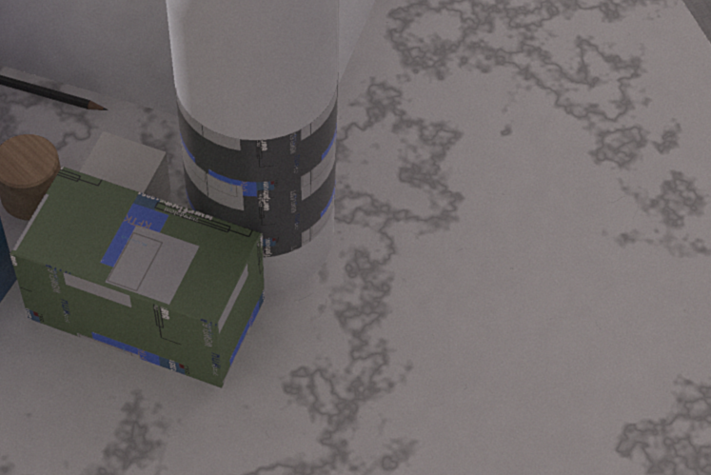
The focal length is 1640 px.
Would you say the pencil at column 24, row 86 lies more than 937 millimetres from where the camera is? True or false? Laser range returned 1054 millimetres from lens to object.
true
